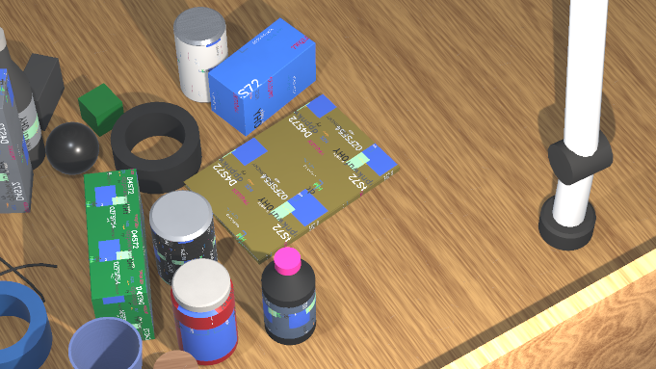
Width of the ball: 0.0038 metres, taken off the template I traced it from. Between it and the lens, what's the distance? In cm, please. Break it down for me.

0.0038 metres can't be right, so I'll go by the picture.
Real span ≈ 6.5 cm
Endpoints: (45, 148), (98, 148)
Span in the image = 98 - 45 = 53 px
Focal length ≈ 1610 px
Distance from the camera = focal length * real span / span in the image = 1610 * 6.5 / 53 = 197.5 cm
